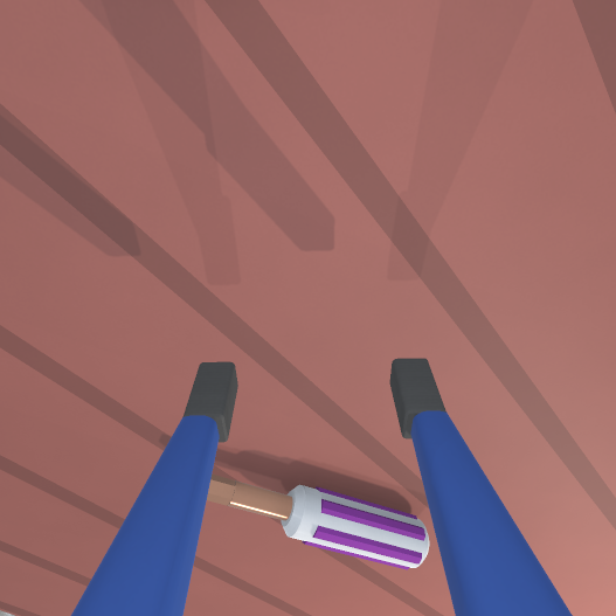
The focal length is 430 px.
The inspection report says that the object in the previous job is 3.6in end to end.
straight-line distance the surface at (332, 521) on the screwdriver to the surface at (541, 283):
4.5in
